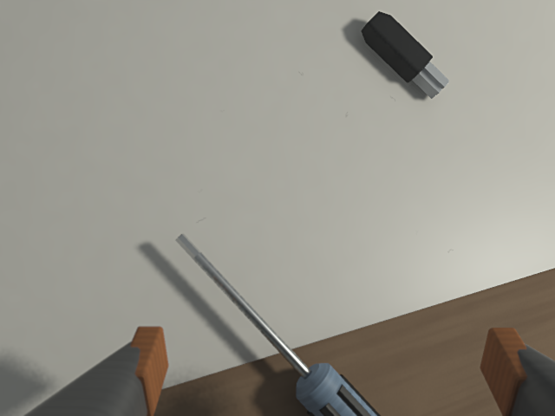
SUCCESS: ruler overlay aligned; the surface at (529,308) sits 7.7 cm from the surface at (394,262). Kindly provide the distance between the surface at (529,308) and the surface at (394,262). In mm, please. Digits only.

77

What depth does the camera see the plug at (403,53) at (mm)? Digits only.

245

